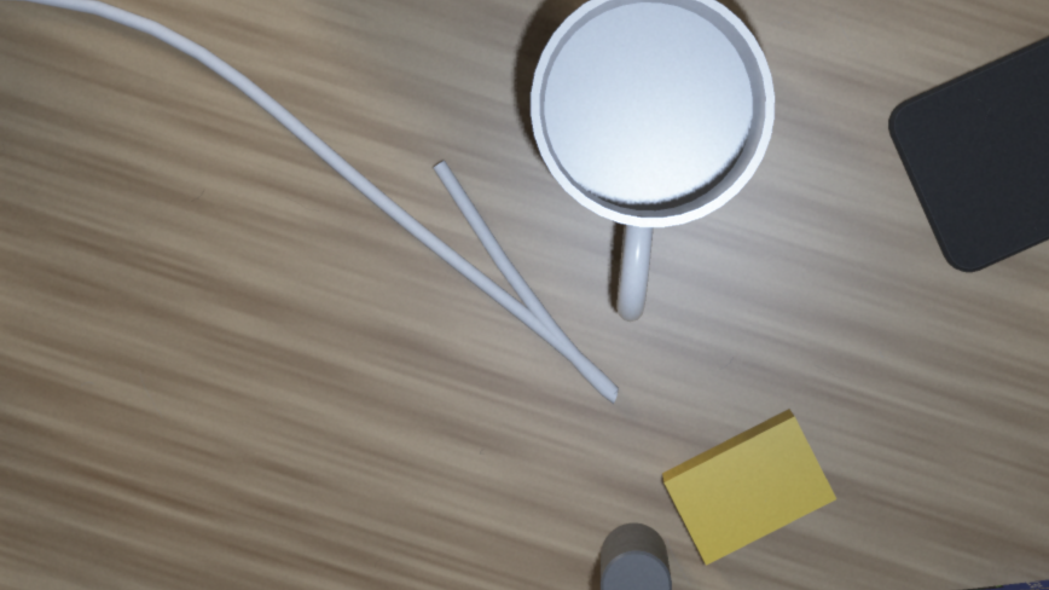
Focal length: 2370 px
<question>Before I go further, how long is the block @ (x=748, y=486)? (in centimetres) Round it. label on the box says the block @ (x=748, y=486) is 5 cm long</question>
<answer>5</answer>
